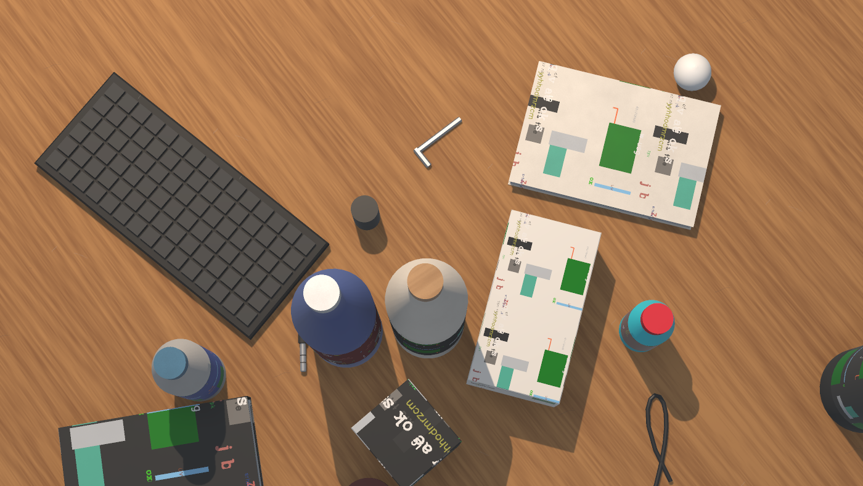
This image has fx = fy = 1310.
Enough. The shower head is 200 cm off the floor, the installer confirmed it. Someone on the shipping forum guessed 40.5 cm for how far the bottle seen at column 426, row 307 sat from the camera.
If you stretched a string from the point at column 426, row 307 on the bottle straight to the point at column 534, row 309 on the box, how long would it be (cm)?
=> 21.3 cm.
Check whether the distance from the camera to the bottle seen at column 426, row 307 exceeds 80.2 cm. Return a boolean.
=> True
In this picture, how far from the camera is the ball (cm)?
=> 138.2 cm.
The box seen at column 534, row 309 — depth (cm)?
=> 131.2 cm.
